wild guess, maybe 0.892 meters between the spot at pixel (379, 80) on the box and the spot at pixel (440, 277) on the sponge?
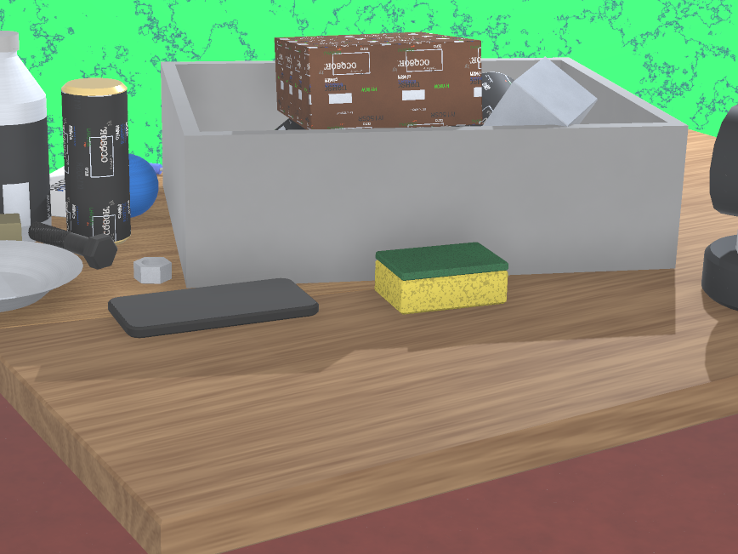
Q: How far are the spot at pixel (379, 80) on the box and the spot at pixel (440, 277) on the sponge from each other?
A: 0.173 meters
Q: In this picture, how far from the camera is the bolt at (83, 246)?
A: 1.178 meters
